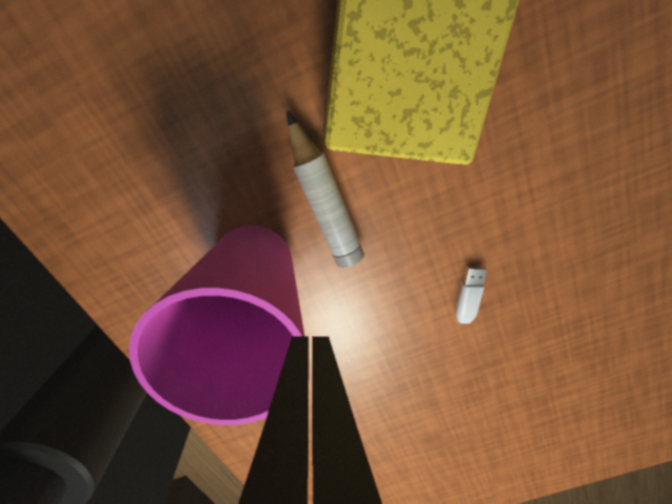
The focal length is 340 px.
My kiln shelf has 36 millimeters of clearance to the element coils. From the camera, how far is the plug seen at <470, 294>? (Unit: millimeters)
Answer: 230 millimeters
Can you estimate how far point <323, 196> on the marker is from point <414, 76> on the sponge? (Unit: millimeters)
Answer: 71 millimeters
